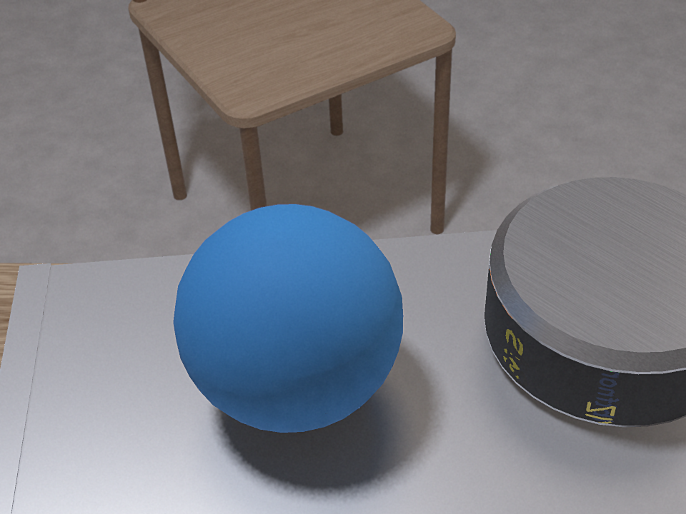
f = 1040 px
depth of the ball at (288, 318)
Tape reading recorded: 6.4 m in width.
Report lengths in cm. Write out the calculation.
6.4 m can't be right, so I'll go by the picture.
Physical size ~ 6.4 cm
Edges: (186, 267), (390, 369)
Apparent size = sqrt((390 - 186)**2 + (369 - 267)**2) = 228 px
Distance from the camera = focal length * physical size / apparent size = 1040 * 6.4 / 228 = 29.2 cm
